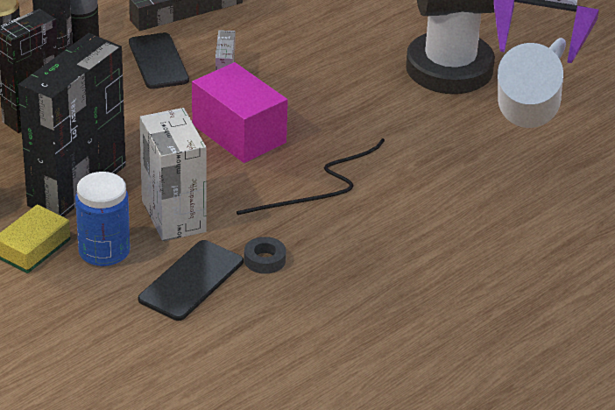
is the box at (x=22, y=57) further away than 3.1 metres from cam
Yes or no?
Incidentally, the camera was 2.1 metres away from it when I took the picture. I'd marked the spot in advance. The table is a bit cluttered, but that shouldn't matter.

No

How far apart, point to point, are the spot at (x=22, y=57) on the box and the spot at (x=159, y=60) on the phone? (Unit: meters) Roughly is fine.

0.2 metres

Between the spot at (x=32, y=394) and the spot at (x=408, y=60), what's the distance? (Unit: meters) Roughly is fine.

0.7 metres

